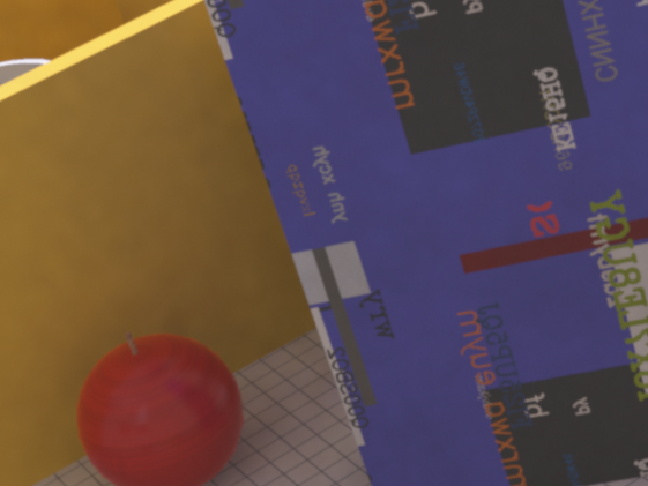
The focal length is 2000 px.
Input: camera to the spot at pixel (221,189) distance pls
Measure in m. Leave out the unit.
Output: 0.872
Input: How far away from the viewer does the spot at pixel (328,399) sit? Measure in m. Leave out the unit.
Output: 0.867
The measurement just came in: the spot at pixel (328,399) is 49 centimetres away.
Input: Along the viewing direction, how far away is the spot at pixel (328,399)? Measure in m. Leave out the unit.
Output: 0.49
